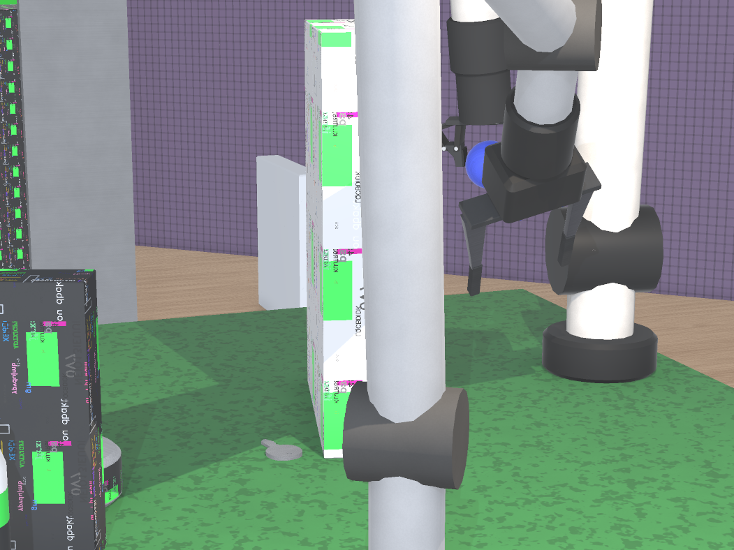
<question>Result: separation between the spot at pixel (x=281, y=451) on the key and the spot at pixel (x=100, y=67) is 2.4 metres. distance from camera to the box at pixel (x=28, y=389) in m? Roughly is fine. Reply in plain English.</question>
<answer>The distance from the camera to the box at pixel (x=28, y=389) is 0.95 metres.</answer>
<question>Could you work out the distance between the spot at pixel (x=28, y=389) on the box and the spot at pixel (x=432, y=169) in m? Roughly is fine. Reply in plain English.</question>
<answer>The vector from the spot at pixel (x=28, y=389) on the box to the spot at pixel (x=432, y=169) has a length of 0.33 metres.</answer>
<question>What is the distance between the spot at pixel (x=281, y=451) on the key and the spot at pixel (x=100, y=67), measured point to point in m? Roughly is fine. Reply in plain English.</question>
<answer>The spot at pixel (x=281, y=451) on the key and the spot at pixel (x=100, y=67) are 2.4 metres apart.</answer>
